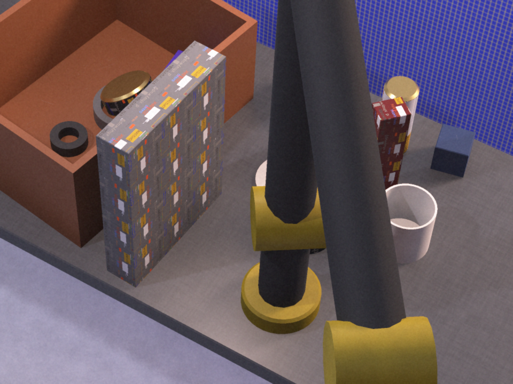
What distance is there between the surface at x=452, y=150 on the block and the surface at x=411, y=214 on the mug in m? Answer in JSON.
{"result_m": 0.12}

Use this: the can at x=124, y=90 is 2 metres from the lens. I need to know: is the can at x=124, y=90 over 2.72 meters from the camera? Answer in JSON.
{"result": false}

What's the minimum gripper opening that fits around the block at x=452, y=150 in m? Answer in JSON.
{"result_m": 0.05}

